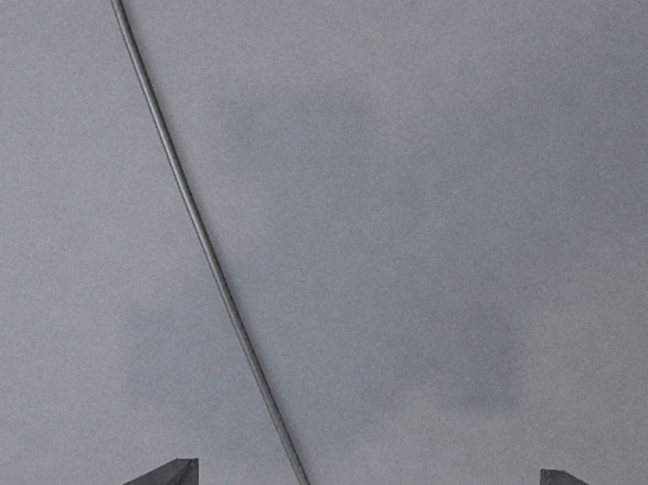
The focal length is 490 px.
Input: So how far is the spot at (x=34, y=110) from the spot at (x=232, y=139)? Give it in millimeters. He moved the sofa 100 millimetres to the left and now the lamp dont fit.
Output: 88 millimetres
